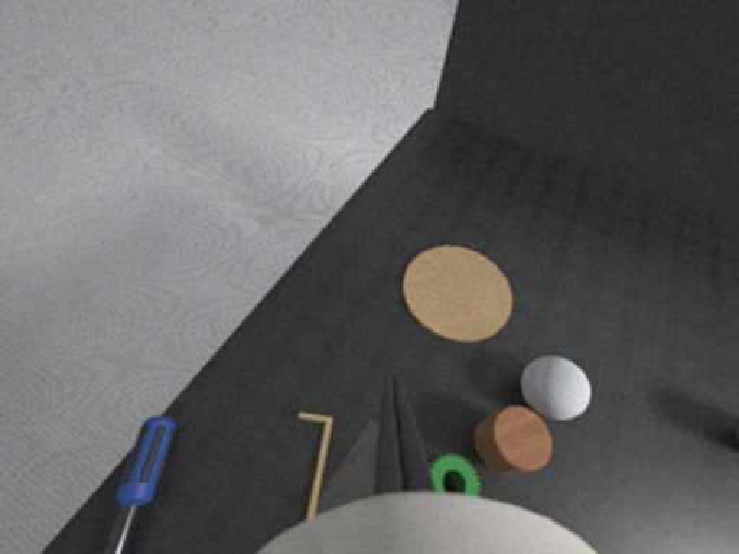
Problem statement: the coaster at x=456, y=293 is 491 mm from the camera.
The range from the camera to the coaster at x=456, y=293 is 491 mm.
